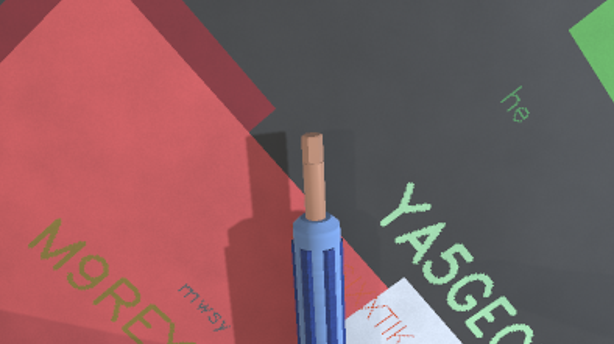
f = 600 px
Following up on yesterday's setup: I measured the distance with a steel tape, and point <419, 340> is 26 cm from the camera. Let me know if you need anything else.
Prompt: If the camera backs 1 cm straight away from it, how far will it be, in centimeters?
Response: 27 cm

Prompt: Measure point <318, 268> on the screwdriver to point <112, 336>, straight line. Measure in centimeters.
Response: 9 cm

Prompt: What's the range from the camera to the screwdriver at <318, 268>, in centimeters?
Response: 22 cm

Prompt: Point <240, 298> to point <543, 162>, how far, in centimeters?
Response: 13 cm

